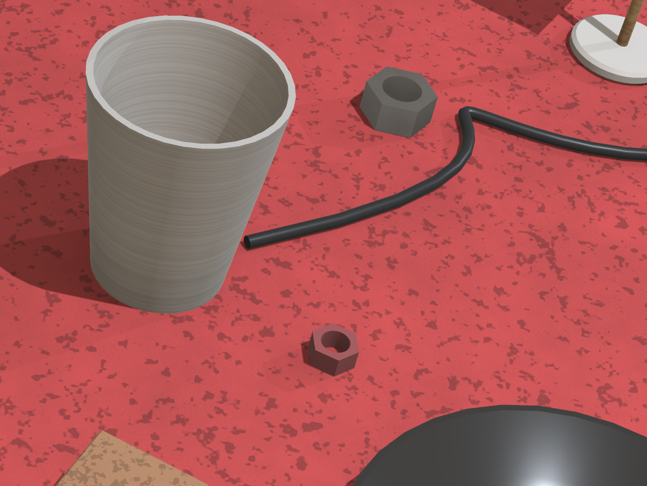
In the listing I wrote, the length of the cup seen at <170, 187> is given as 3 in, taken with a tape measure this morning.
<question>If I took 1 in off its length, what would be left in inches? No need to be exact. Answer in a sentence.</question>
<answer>That comes to 2 in.</answer>
